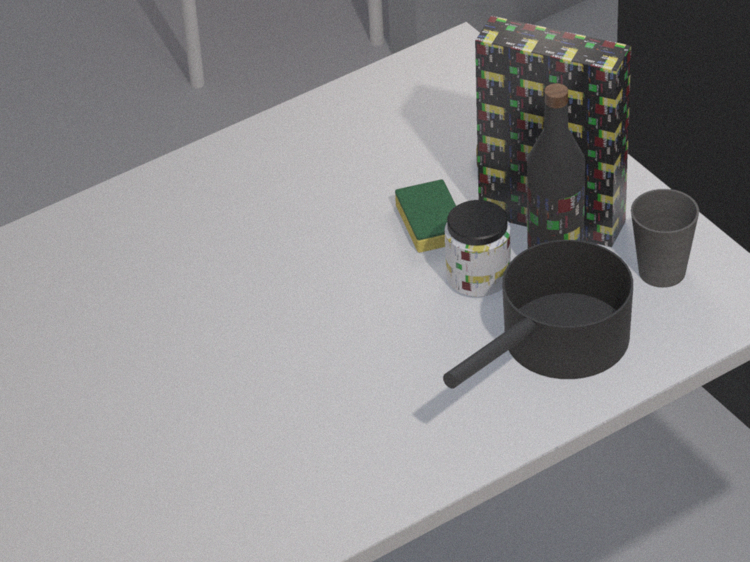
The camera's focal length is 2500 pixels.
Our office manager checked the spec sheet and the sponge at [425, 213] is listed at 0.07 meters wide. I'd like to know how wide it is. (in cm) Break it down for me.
Physical size ≈ 7.0 cm (as stated)
No estimate is needed, so the answer is 7.0 cm.
